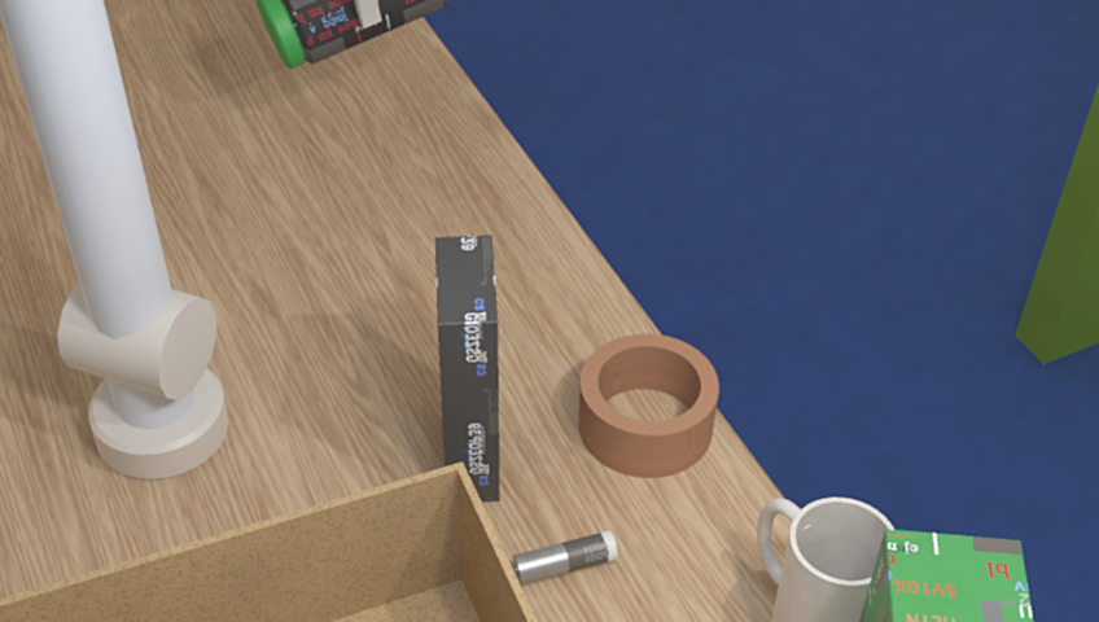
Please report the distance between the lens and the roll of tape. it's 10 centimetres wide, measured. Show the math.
Physical span ≈ 10.0 cm (given)
Opposite edges: (580, 403), (716, 409)
Span in pixels = √((716 − 580)² + (409 − 403)²) = 136 px
Focal length ≈ 1490 px
Depth = focal length × physical span / span in pixels = 1490 × 10.0 / 136 = 109.6 cm
